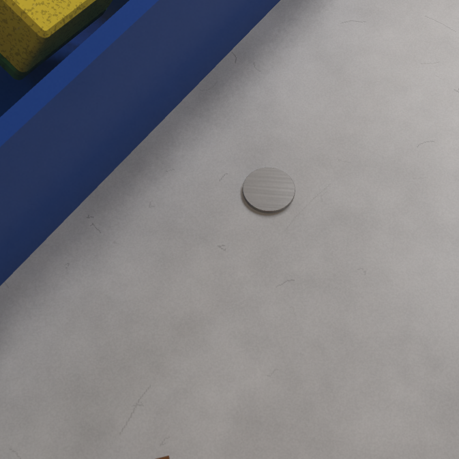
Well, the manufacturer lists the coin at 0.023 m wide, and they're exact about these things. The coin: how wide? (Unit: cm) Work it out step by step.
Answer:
Actual size ≈ 2.3 cm, as given
No estimate is needed, so the answer is 2.3 cm.
